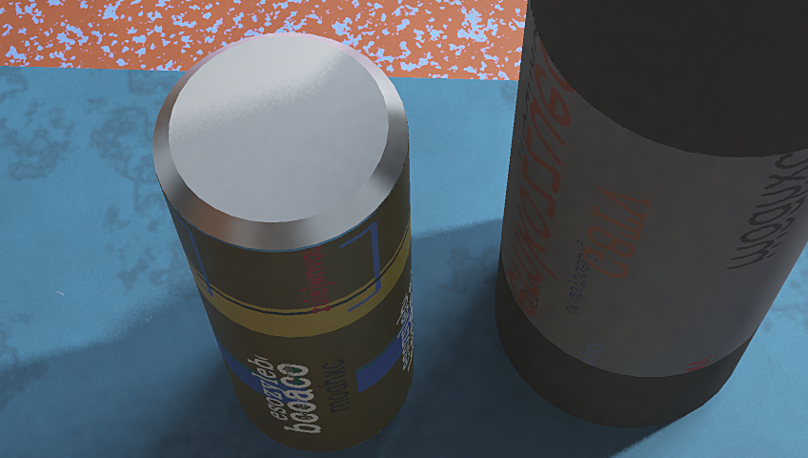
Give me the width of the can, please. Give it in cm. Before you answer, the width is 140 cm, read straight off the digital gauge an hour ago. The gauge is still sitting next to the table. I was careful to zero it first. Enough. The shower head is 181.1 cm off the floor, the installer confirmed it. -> About 5.1 cm, going by the photo. Is 140 cm a typo?
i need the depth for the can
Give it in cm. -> 25.2 cm
